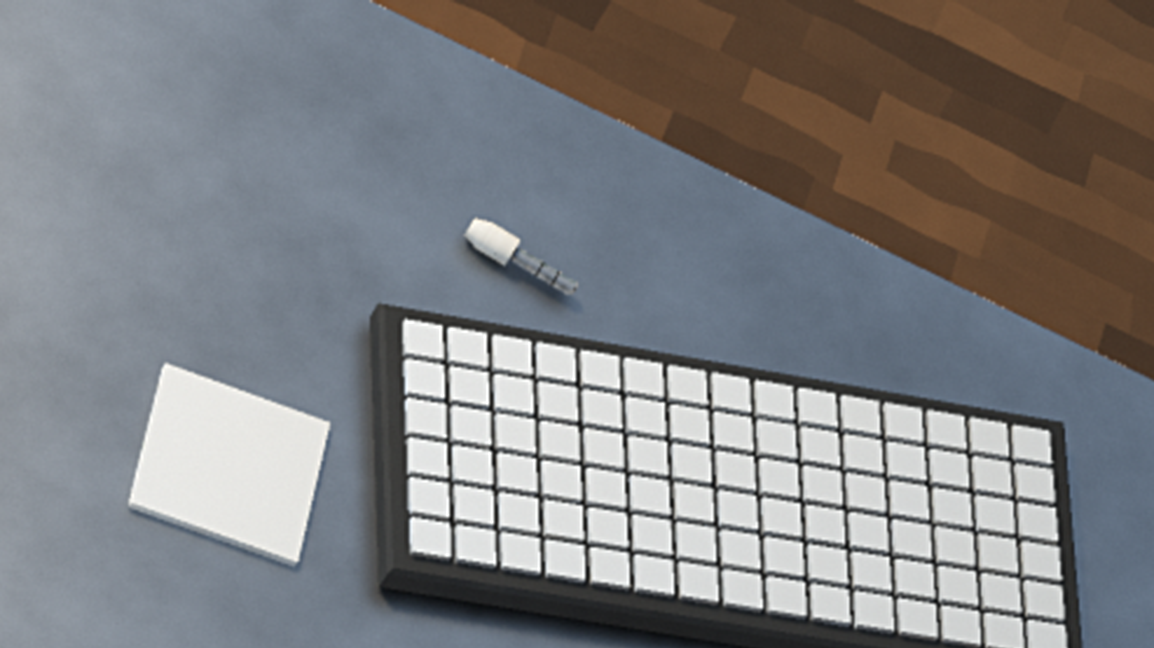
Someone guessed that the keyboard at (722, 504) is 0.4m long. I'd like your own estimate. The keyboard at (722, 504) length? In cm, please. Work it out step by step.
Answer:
Distance ≈ 343.6 cm
Edges: (375, 444), (1073, 558)
Size in the image = sqrt((1073 - 375)^2 + (558 - 444)^2) = 707 px
Focal length ≈ 8500 px
Real size = distance * size in the image / focal length = 343.6 * 707 / 8500 = 28.6 cm
